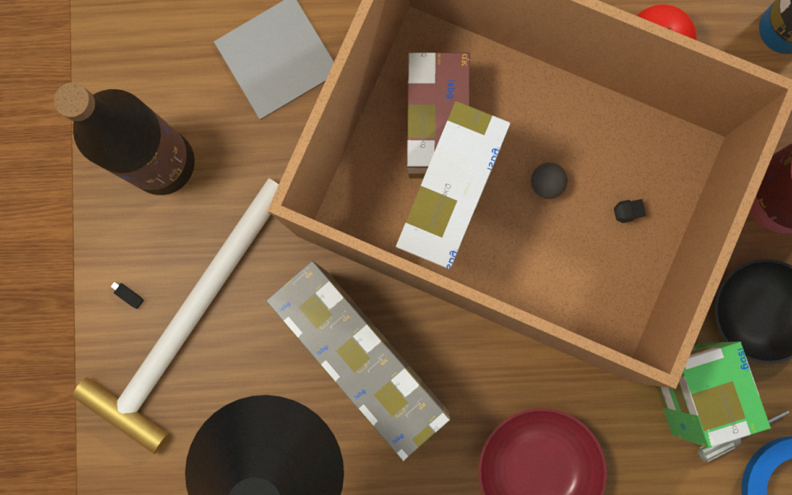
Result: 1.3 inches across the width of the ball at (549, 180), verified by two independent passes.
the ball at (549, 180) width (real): 1.3 inches
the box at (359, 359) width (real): 2.1 inches
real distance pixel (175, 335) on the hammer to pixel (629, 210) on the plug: 17.1 inches
